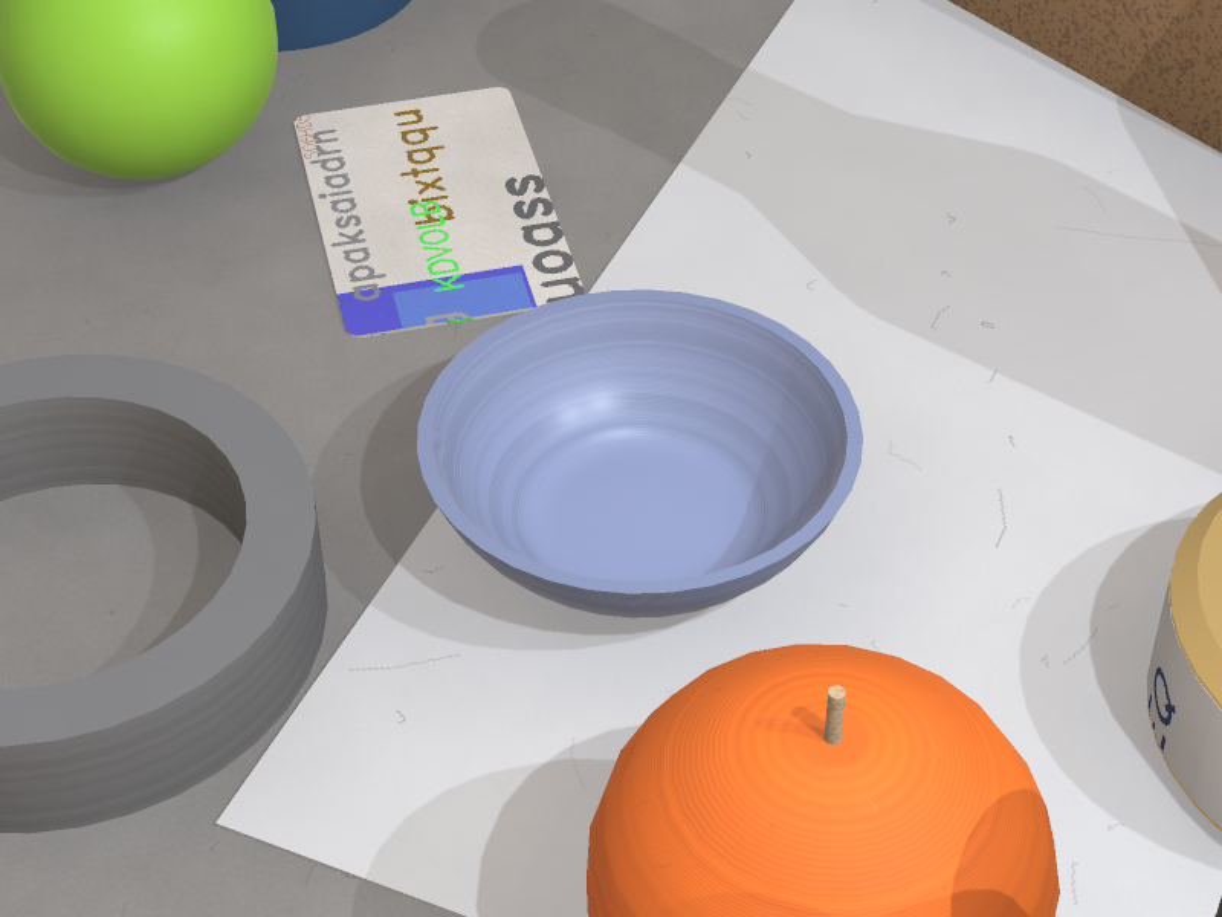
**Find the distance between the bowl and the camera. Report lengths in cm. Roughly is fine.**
47 centimeters

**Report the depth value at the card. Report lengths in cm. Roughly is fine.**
53 centimeters

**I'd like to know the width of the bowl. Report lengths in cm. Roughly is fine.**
8 centimeters

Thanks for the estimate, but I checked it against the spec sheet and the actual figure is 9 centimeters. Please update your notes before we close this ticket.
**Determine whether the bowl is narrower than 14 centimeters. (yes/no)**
yes

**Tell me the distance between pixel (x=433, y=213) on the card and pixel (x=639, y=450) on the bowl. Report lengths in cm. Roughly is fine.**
10 centimeters

